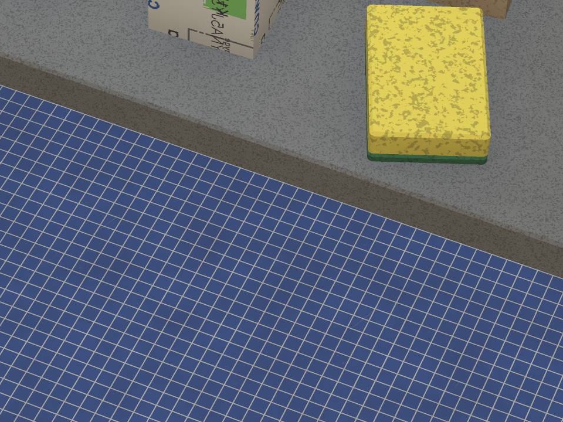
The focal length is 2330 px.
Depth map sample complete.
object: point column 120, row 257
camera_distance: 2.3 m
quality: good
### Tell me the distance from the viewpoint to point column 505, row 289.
2.29 m.

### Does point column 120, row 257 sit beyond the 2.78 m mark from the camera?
No.

